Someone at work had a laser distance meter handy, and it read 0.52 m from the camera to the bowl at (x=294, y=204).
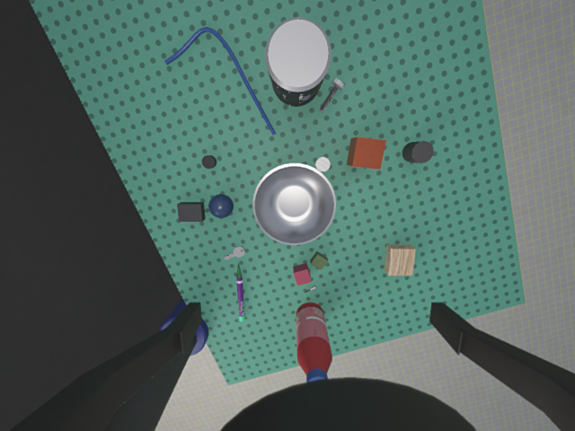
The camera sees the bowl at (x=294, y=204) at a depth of 0.52 m.
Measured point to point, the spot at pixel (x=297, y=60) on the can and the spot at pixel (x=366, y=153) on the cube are 0.19 m apart.
